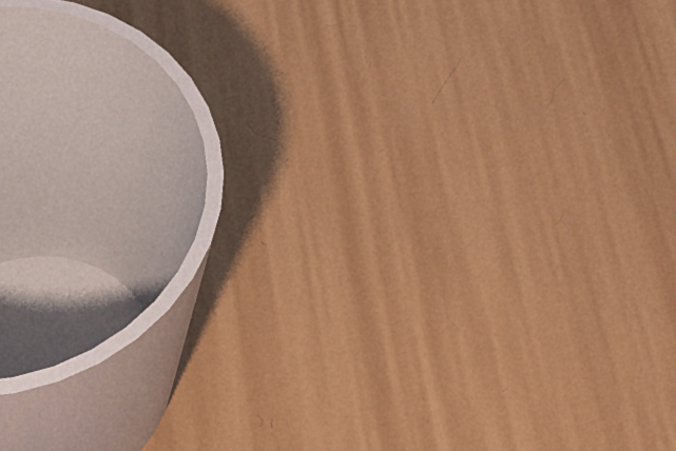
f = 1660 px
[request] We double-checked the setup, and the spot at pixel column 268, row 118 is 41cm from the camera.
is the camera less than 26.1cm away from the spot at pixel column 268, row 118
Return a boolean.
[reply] False
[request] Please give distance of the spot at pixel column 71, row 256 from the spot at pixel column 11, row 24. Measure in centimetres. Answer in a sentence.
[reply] I get 7.2cm.
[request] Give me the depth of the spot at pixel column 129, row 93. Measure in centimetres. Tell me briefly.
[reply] 33.2cm from the camera.
